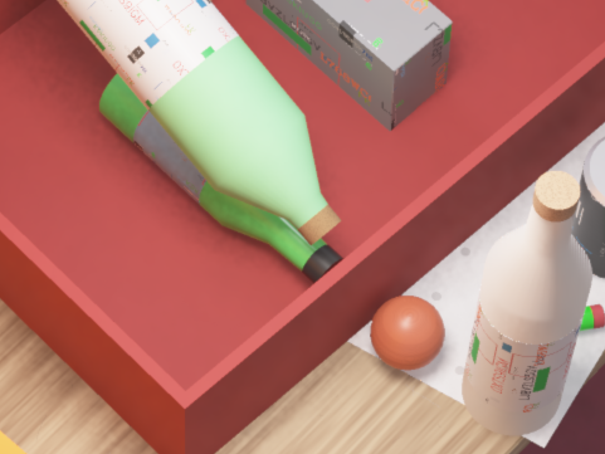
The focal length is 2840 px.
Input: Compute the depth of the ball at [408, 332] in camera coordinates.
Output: approx. 6.9 feet
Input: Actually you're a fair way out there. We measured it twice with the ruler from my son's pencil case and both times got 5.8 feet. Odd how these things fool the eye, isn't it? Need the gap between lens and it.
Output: 5.8 feet
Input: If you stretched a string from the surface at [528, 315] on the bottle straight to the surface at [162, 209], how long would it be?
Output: approx. 1 foot
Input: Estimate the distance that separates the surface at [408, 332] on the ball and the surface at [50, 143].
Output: approx. 0.9 feet
